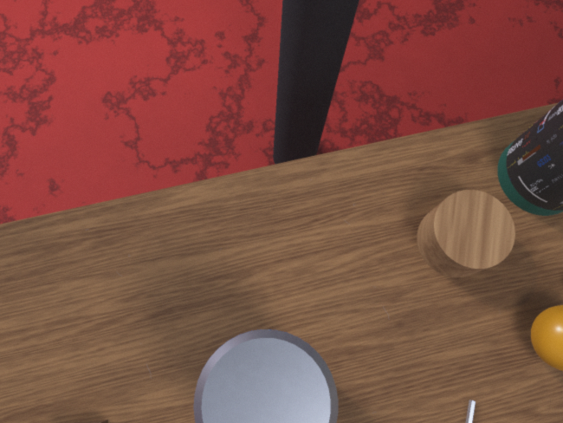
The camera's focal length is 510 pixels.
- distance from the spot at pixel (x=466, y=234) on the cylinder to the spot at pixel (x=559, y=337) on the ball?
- around 3.3 inches
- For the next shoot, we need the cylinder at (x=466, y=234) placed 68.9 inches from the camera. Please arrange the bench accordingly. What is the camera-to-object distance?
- around 13.4 inches
